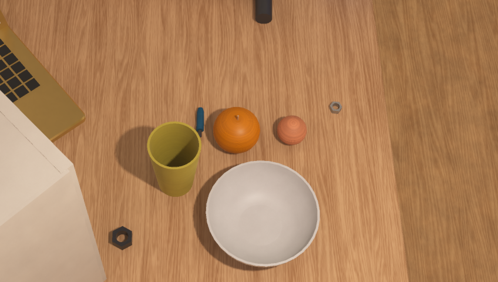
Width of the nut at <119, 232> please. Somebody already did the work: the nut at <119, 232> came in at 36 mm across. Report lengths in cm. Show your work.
True span = 3.6 cm (as stated)
So the width is 3.6 cm.
